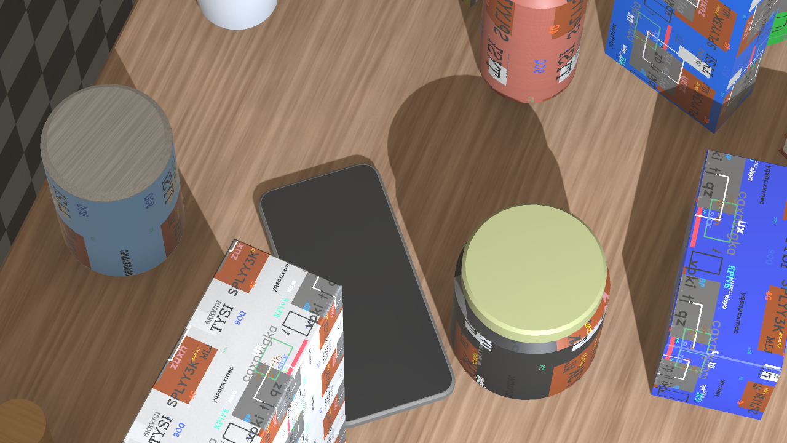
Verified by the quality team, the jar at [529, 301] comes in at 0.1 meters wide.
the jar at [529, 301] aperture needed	0.1 meters
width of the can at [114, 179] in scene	0.08 meters
